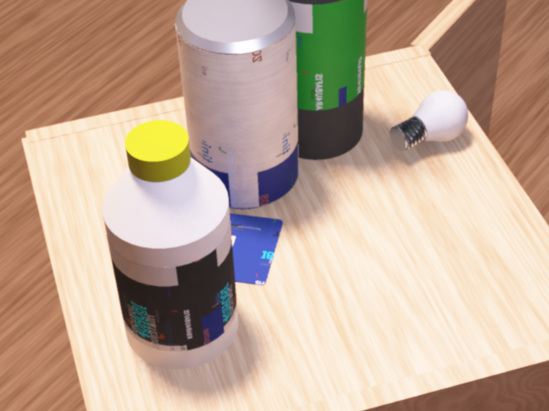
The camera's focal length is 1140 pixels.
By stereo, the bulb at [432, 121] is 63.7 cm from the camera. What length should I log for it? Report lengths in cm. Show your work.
Distance from the camera: about 63.7 cm (your figure)
Opposite edges: (391, 127), (467, 110)
Size in pixels = sqrt((467 - 391)^2 + (127 - 110)^2) = 78 px
Physical size = distance from the camera * size in pixels / focal length = 63.7 * 78 / 1140 = 4.4 cm
